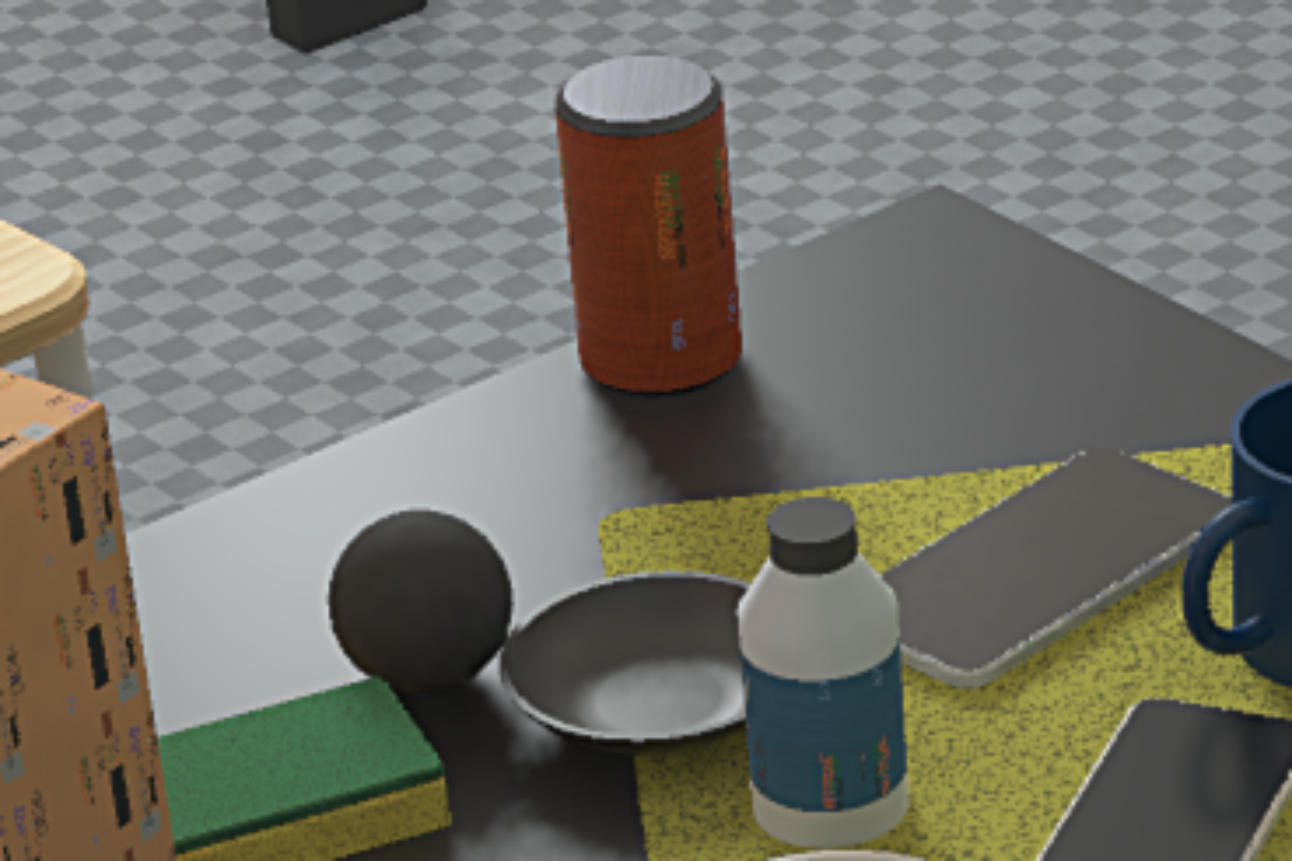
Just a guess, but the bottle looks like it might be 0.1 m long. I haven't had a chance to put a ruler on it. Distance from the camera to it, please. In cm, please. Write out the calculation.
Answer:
Physical size ≈ 12.3 cm
Endpoints: (810, 498), (832, 843)
Size in pixels = √((832 − 810)² + (843 − 498)²) = 346 px
Focal length ≈ 5030 px
Depth = focal length × physical size / size in pixels = 5030 × 12.3 / 346 = 178.8 cm
